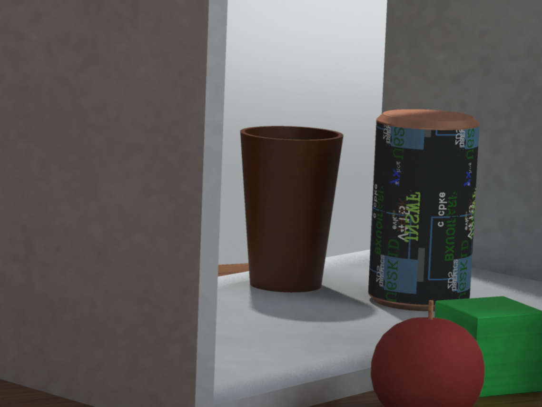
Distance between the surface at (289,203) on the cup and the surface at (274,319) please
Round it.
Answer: ~0.1 metres
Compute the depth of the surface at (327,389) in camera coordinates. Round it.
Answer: ~1.2 metres
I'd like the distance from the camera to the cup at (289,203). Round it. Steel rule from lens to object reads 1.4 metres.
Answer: 1.4 metres
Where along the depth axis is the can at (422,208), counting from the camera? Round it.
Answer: ~1.4 metres
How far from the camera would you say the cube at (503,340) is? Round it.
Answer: ~1.2 metres
